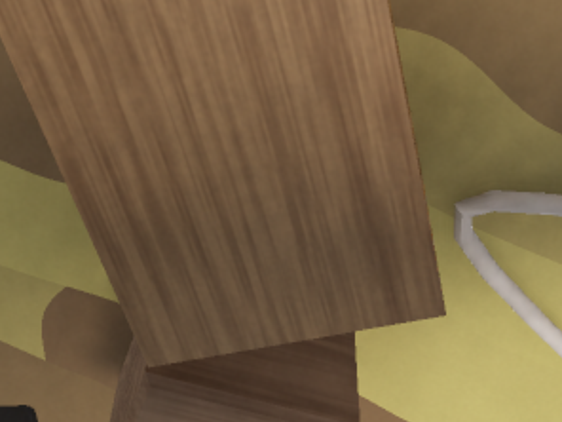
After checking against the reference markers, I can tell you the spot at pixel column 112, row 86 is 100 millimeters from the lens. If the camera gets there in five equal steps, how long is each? 20 millimeters
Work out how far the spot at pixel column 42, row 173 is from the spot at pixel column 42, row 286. 21 millimeters
